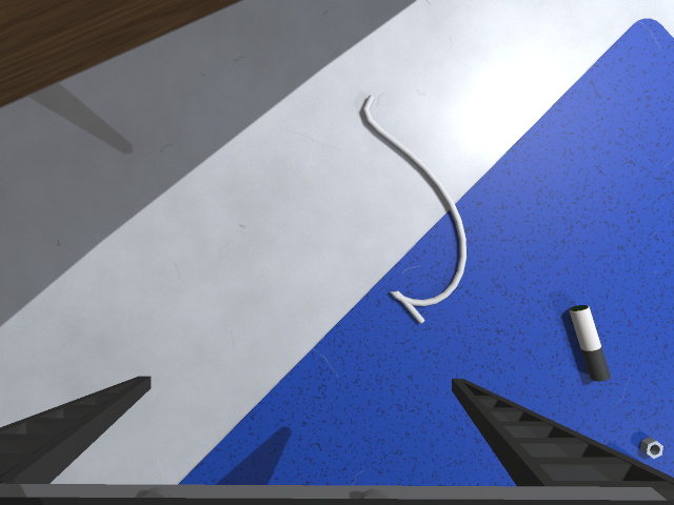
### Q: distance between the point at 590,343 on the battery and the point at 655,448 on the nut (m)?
0.083

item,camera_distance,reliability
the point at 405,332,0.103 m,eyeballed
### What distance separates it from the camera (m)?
0.236

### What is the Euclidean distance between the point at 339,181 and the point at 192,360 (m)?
0.135

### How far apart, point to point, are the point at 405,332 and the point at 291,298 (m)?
0.071

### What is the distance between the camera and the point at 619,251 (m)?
0.239

